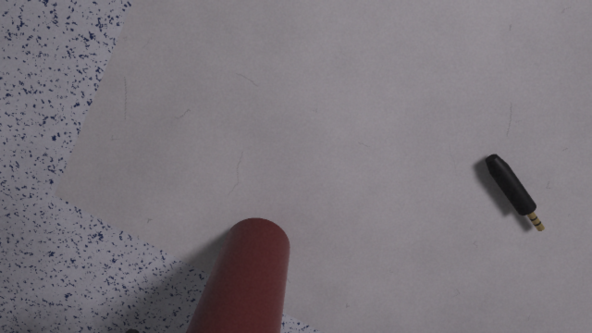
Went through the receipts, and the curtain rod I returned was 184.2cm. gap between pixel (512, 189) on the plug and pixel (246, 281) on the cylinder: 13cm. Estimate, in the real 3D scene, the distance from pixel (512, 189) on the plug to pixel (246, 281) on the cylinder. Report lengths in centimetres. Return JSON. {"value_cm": 13}
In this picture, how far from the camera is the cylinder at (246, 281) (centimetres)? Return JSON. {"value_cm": 16.4}
